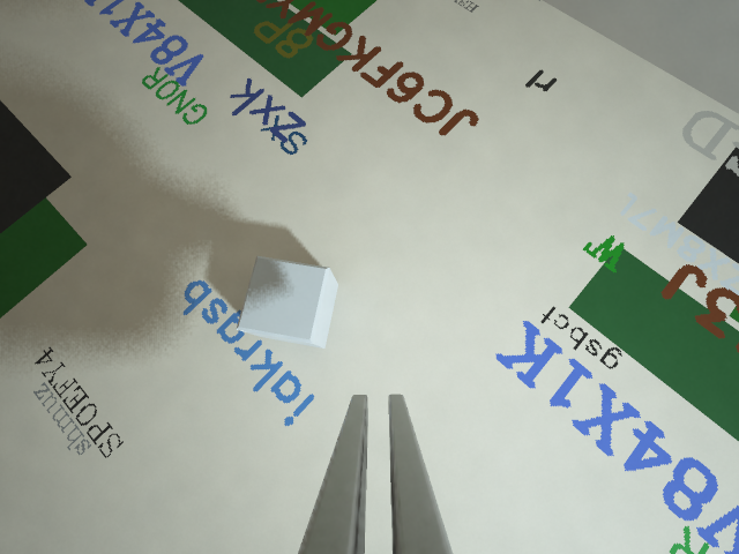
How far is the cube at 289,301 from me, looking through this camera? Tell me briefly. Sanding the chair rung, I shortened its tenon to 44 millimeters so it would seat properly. Roughly 150 millimeters from the viewpoint.
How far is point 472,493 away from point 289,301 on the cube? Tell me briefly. Close to 121 millimeters.
